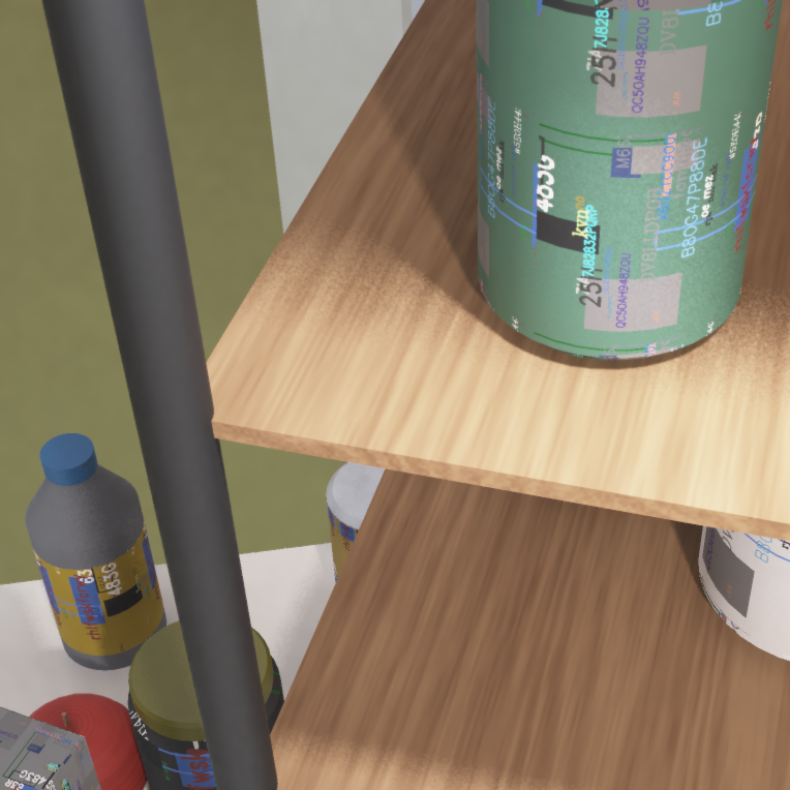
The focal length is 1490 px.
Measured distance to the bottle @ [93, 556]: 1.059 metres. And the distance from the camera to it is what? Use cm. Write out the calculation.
Depth ~ 105.9 cm (from the question)
Answer: 105.9 cm
